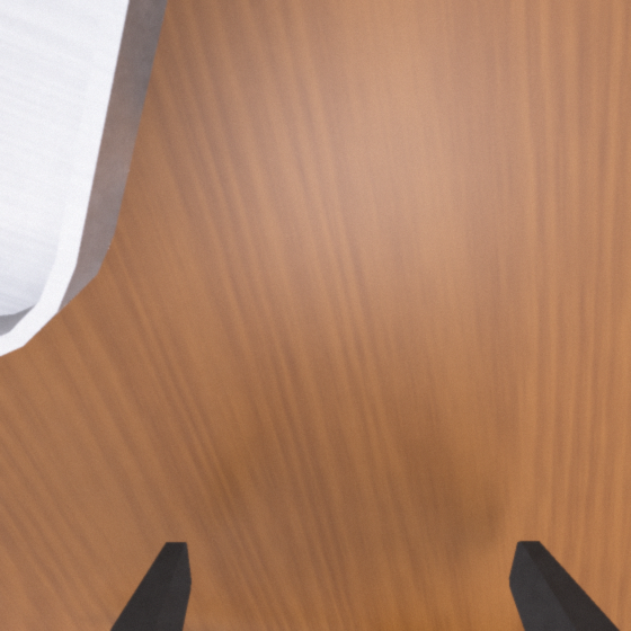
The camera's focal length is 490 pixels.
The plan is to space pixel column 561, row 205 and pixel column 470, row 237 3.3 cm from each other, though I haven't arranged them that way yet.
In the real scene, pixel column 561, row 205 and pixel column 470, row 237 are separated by 1.6 cm, point to point.
